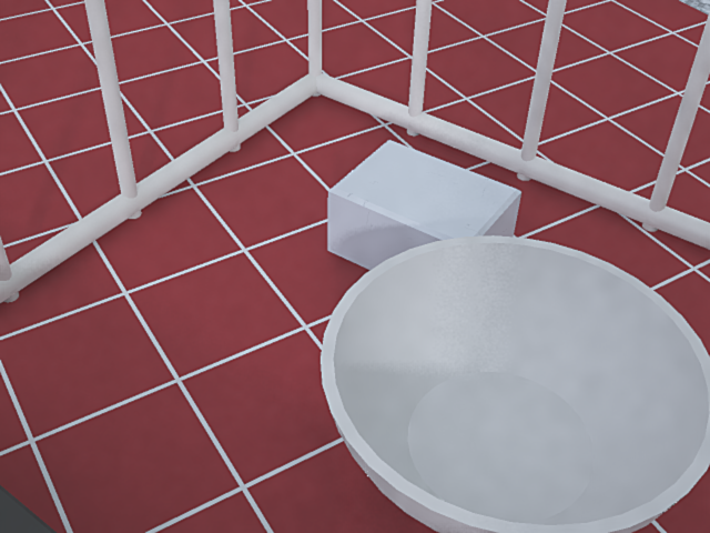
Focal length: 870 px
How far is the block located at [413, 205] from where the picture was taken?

About 257mm.

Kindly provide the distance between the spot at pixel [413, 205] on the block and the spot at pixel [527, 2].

About 212mm, straight-line.

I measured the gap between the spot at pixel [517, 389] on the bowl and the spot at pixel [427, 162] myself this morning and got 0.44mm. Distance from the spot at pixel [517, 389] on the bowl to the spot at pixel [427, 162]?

I think there's been a mix-up: it looks like 80mm, not 0.44mm.

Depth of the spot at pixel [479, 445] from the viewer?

Approximately 220mm.

